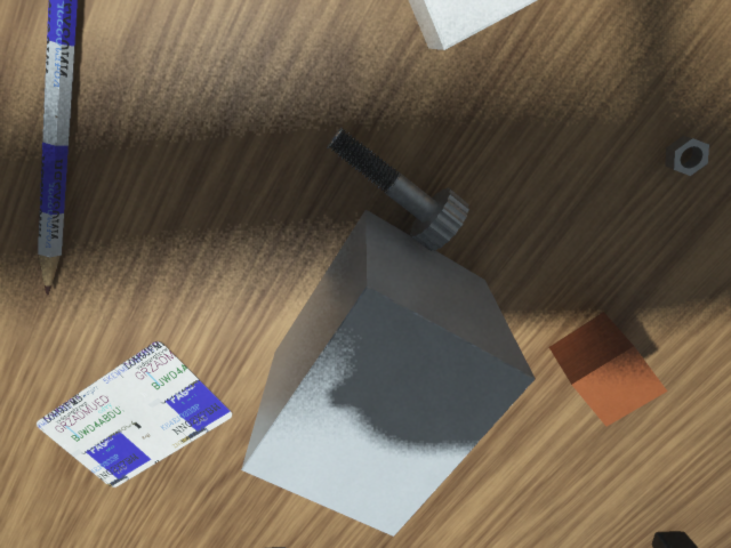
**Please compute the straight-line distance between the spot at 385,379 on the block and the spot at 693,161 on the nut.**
roughly 15.3 cm

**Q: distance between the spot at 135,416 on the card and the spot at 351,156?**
About 17.2 cm.

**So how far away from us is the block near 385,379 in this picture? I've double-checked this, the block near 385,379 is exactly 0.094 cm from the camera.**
0.094 cm can't be right. It looks like about 16.1 cm.

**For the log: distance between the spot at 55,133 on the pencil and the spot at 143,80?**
Roughly 3.8 cm in a straight line.

